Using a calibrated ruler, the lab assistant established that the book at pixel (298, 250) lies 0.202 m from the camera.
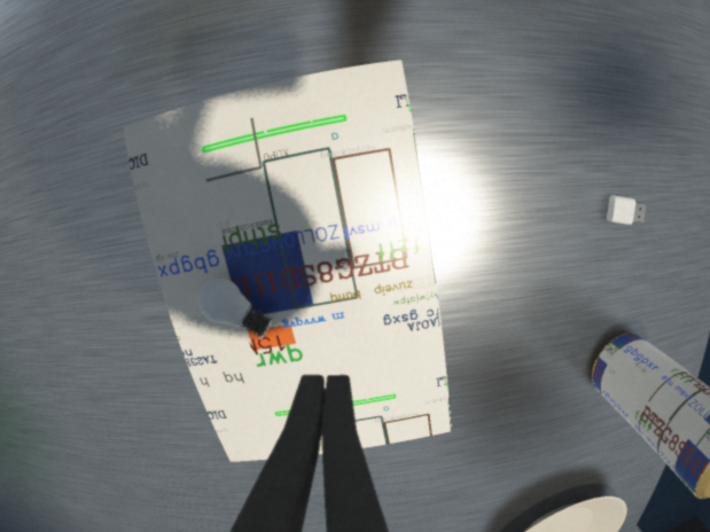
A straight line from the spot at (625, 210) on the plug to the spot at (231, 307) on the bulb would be 0.245 m long.
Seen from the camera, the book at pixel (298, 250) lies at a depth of 0.202 m.
